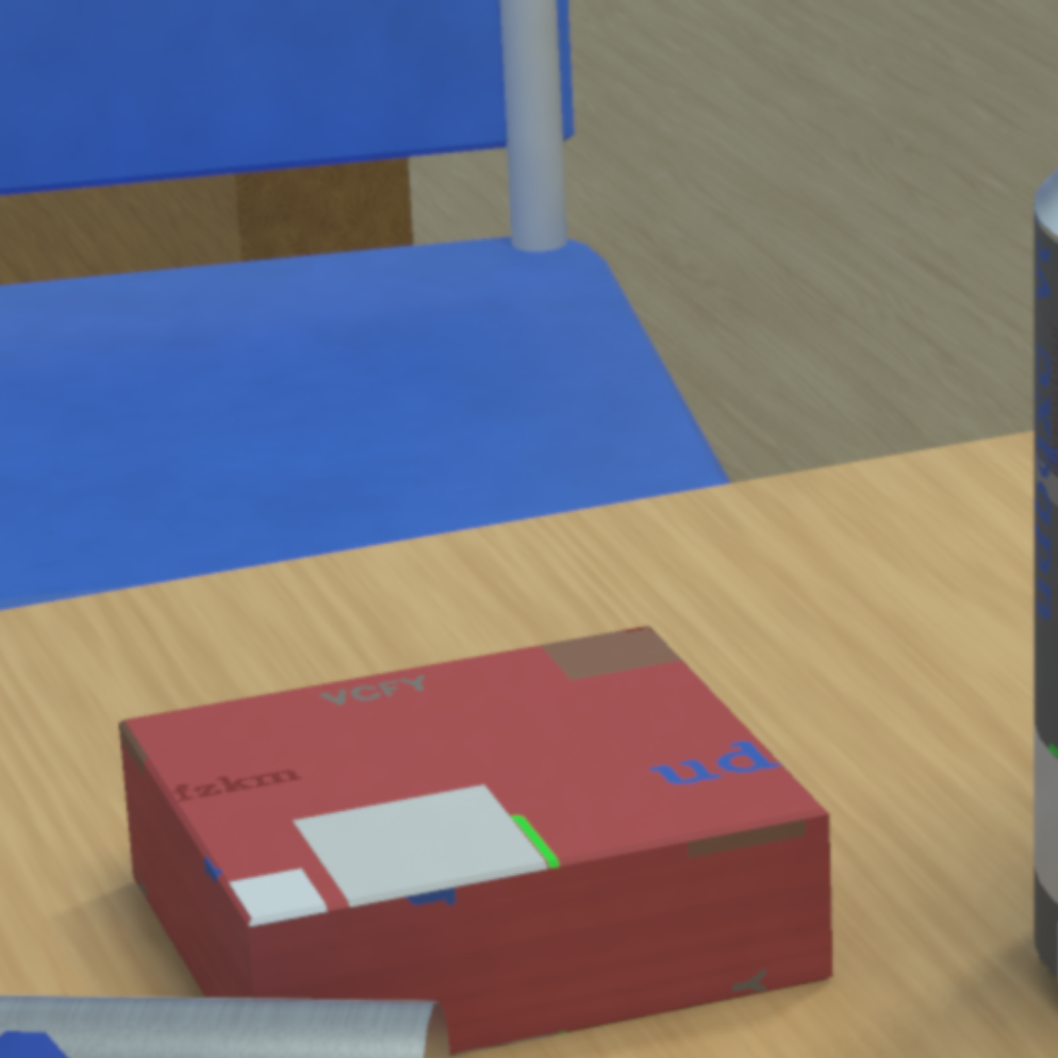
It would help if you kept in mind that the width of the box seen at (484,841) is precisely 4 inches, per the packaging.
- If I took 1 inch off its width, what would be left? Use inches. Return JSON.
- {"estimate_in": 3}
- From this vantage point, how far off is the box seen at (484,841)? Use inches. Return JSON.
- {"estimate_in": 25.7}
